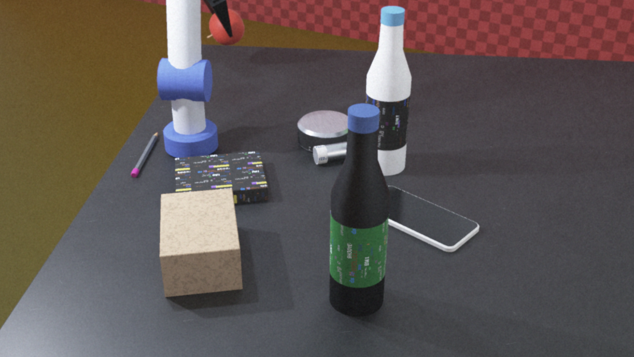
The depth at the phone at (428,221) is 0.939 m.
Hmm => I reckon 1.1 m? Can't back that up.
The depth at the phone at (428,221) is 0.939 m.
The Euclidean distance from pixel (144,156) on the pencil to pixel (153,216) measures 0.148 m.
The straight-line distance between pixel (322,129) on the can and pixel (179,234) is 0.34 m.
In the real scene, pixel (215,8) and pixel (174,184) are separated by 0.347 m, point to point.
